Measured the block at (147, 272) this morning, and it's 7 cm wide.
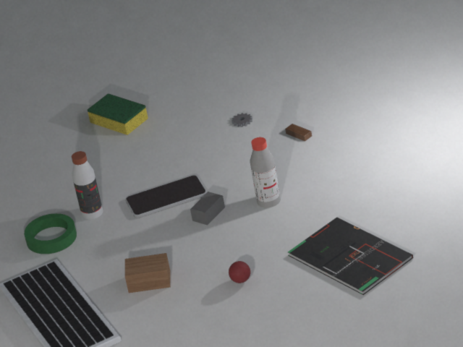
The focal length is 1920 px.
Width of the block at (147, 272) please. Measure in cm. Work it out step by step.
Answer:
Physical size ≈ 7.0 cm (as stated)
So the width is 7.0 cm.
